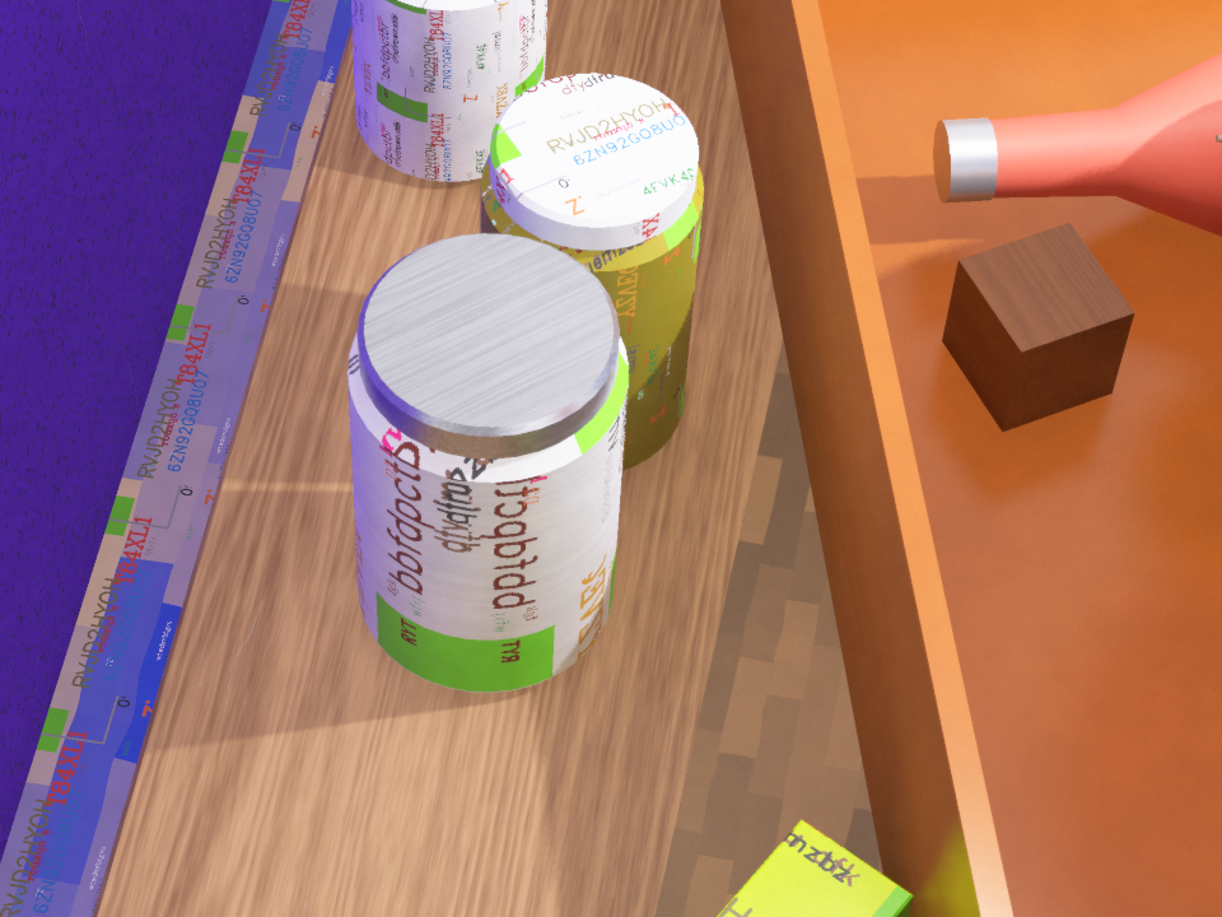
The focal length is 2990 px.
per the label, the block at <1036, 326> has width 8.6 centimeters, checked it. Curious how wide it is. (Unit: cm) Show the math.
Actual size ≈ 8.6 cm, as given
No estimate is needed, so the answer is 8.6 cm.
